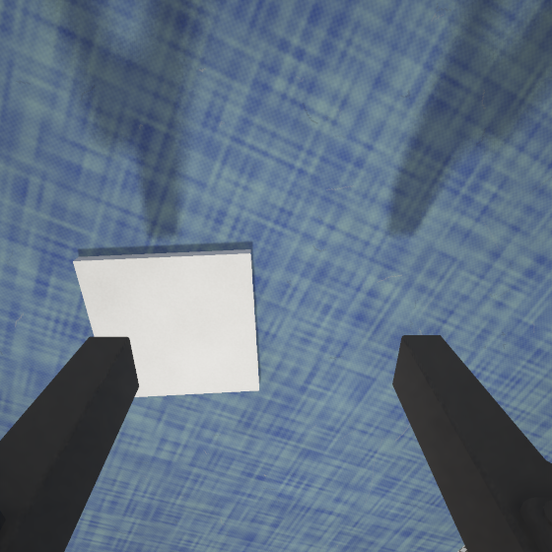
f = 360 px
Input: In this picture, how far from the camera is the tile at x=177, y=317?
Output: 127 millimetres
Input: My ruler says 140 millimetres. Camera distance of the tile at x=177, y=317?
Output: 140 millimetres
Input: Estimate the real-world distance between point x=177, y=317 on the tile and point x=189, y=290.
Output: 13 millimetres
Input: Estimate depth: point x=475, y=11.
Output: 107 millimetres
